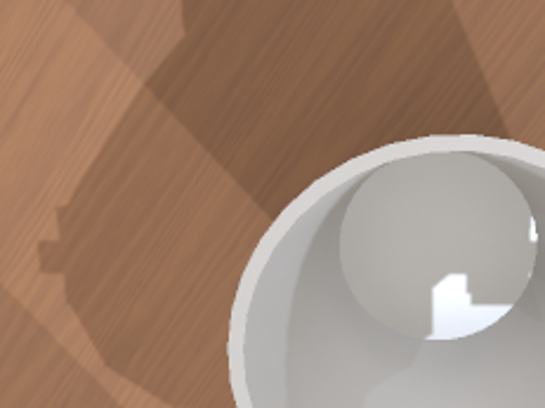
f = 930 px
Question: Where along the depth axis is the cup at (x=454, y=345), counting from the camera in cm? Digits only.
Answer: 26

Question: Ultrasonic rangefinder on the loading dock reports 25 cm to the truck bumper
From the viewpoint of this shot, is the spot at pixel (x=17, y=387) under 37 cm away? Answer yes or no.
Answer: yes

